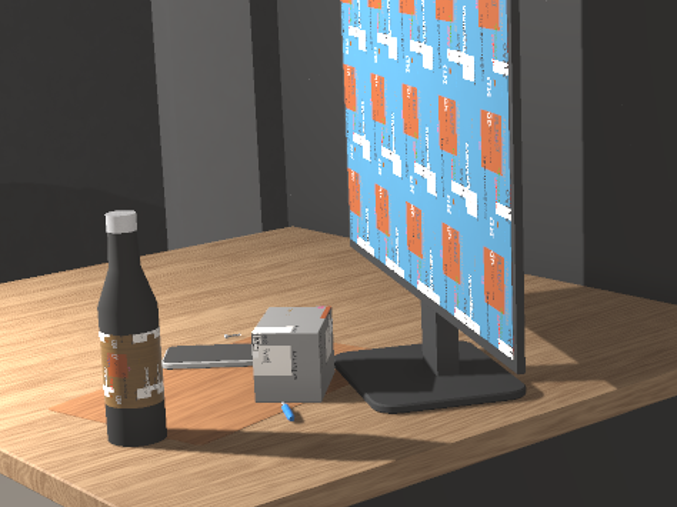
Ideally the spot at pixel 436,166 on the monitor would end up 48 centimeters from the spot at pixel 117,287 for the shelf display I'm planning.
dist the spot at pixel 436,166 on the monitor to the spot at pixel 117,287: 35 centimeters
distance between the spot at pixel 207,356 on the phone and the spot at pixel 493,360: 34 centimeters
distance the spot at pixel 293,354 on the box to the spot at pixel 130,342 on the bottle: 20 centimeters
